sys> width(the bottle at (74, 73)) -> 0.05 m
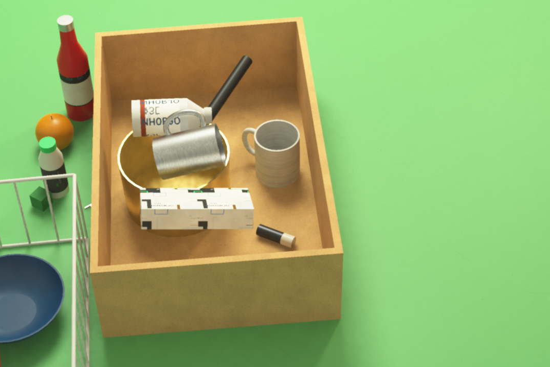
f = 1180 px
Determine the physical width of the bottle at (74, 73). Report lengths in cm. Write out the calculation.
Actual size: about 5.0 cm (given)
No estimate is needed, so the answer is 5.0 cm.
